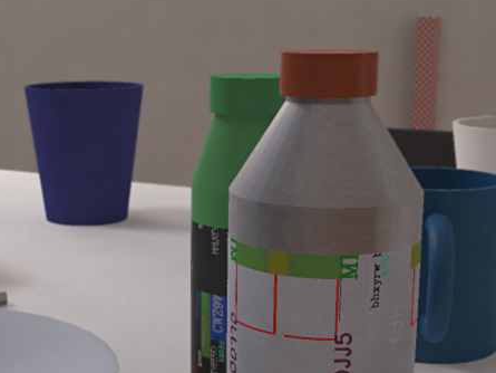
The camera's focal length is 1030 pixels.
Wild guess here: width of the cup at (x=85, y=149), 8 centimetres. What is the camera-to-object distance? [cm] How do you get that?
True span ~ 7.1 cm
Edges: (36, 154), (134, 154)
Span in pixels = 134 - 36 = 98 px
Distance from the camera = focal length * true span / span in pixels = 1030 * 7.1 / 98 = 74.6 cm
